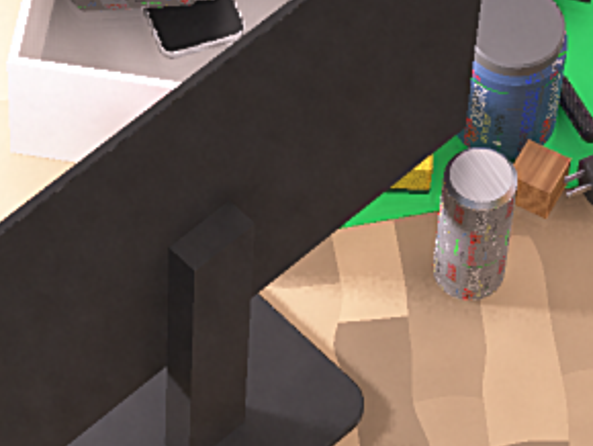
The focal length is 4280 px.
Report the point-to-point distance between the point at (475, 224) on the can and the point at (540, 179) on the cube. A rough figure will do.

Roughly 13 cm

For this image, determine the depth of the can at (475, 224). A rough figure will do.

Roughly 306 cm

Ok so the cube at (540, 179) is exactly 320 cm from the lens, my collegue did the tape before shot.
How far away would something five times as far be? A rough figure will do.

1600 cm

